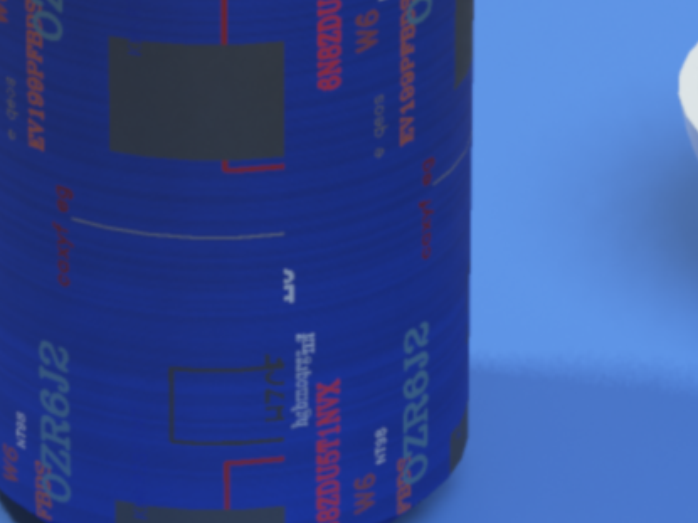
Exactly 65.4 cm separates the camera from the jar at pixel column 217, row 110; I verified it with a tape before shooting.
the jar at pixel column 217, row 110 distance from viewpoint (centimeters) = 65.4
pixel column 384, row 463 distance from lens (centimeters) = 67.9
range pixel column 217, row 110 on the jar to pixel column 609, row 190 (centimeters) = 11.3
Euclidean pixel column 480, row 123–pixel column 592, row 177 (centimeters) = 1.9
